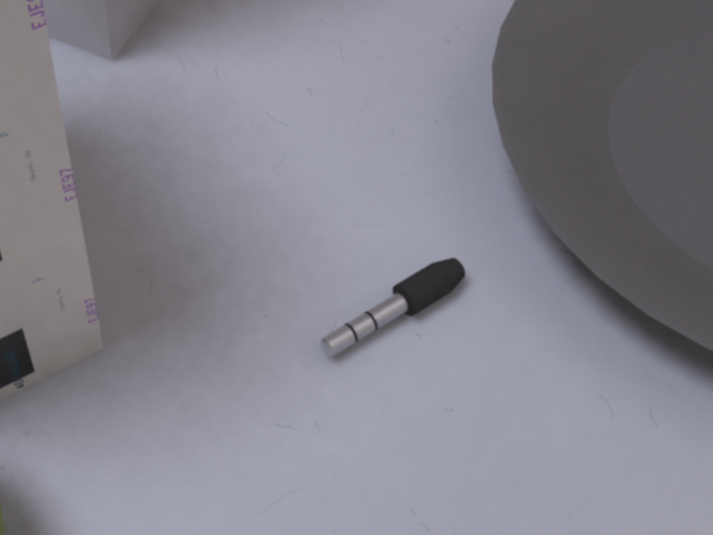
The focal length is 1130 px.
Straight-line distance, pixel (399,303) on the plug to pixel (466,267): 0.03 m.
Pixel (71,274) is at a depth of 0.3 m.
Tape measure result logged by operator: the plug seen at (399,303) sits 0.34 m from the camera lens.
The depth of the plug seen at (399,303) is 0.34 m.
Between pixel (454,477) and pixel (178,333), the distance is 0.09 m.
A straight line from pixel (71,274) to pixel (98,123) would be 0.1 m long.
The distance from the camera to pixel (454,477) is 0.32 m.
